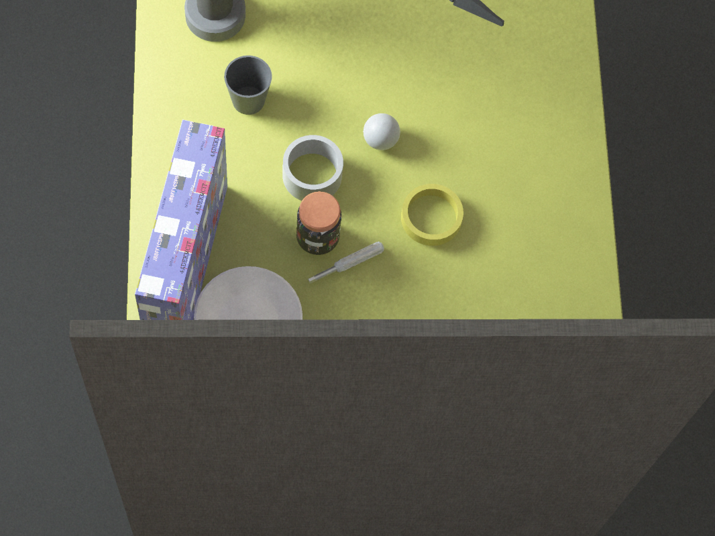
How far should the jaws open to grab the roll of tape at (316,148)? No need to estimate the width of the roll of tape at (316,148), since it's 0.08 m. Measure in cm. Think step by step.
Real size ≈ 8.0 cm (as stated)
So the width is 8.0 cm.
